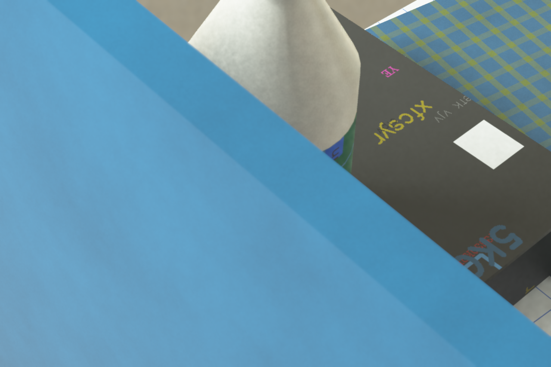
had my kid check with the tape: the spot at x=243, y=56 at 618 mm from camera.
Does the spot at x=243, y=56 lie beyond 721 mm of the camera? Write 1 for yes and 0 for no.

0

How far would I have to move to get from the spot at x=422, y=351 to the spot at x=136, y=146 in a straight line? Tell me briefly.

Straight line: 127 mm.

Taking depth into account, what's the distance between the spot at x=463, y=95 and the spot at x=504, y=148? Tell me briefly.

Straight line: 42 mm.

